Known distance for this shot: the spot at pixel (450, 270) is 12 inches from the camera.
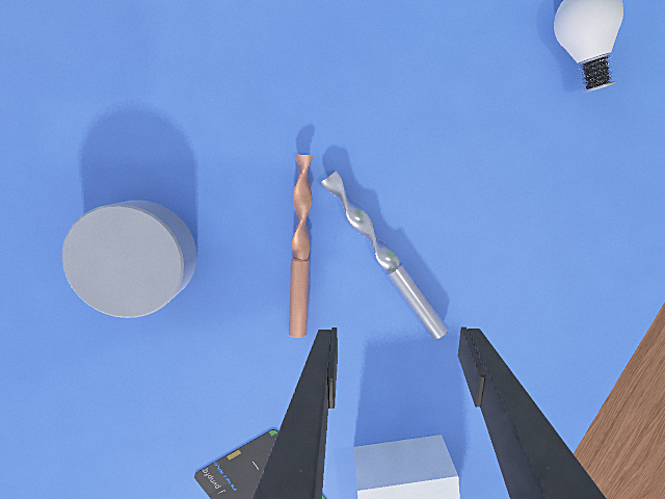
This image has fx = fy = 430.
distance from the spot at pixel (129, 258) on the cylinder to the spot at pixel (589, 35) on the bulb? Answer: 12 inches
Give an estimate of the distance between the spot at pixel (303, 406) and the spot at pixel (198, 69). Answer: 10 inches
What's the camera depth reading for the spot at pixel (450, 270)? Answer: 12 inches
